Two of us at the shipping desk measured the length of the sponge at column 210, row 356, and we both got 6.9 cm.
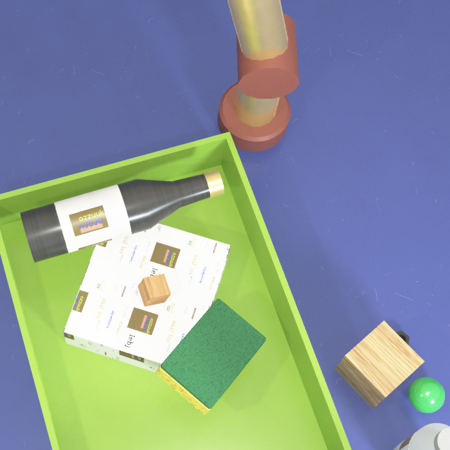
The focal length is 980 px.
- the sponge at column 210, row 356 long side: 6.9 cm
